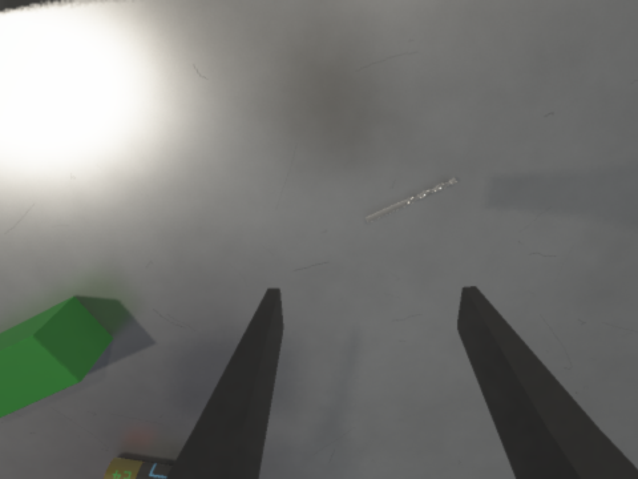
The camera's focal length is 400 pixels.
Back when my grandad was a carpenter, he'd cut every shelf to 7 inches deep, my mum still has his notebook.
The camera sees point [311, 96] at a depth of 8.3 inches.
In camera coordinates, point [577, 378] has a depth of 11.4 inches.
